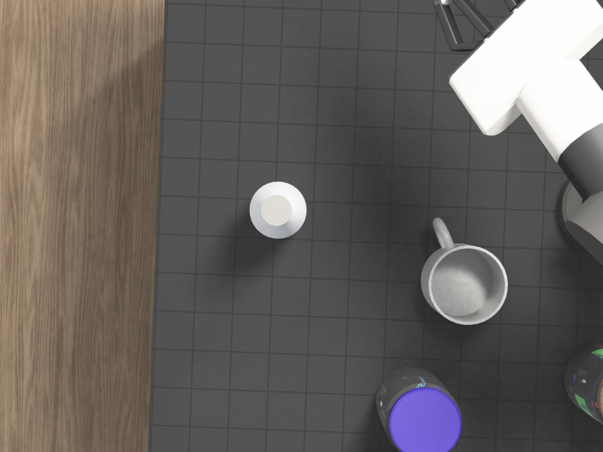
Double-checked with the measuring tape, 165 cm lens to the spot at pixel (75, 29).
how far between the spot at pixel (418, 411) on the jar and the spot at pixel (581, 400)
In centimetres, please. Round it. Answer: 16 cm
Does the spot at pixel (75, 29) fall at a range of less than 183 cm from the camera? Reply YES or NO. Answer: YES
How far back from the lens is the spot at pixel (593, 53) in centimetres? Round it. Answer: 100 cm
